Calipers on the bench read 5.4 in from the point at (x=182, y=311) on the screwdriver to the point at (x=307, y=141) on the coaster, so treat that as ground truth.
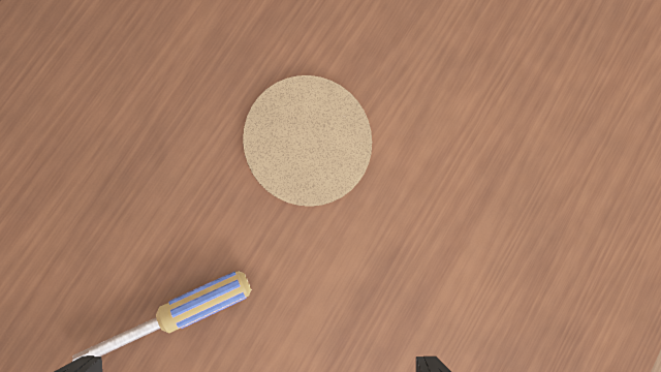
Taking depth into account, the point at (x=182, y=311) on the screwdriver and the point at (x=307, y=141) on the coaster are 5.4 in apart.
